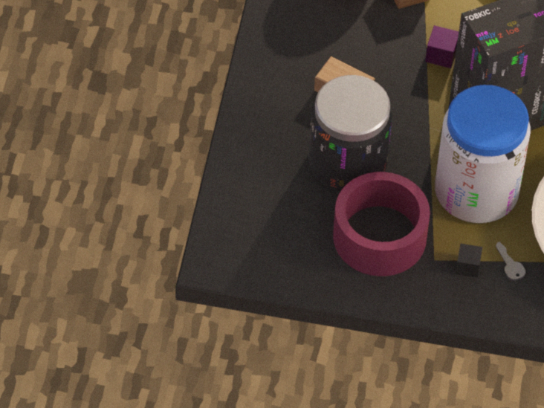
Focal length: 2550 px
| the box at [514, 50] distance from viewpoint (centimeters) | 256 |
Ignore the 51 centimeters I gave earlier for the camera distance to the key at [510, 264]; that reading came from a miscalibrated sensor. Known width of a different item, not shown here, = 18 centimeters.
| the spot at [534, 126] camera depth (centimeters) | 270 |
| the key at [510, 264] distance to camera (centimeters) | 260 |
